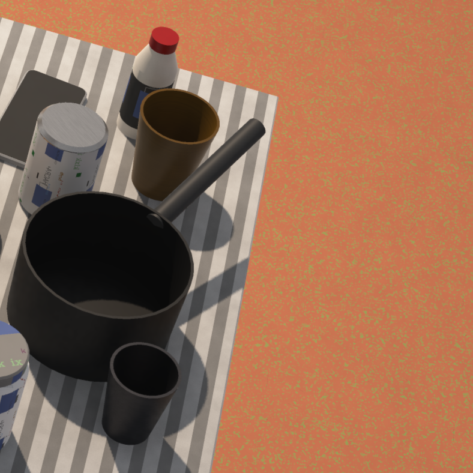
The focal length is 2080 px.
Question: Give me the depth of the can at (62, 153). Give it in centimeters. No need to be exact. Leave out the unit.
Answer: 209

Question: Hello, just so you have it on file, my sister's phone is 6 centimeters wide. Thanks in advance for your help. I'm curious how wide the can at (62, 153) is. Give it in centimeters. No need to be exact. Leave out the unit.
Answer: 7

